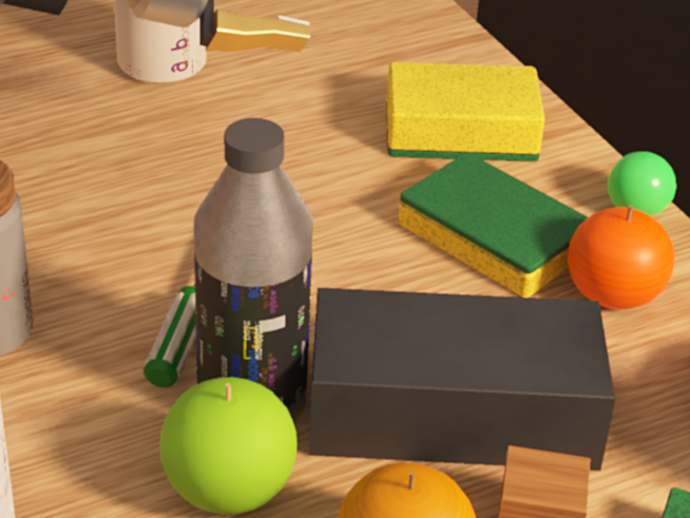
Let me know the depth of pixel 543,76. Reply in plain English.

The z-distance from the camera to pixel 543,76 is 162.6 cm.

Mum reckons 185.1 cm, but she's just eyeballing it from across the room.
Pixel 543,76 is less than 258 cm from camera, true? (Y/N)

Y.

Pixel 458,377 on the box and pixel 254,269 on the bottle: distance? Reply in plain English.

Pixel 458,377 on the box and pixel 254,269 on the bottle are 12.4 cm apart.

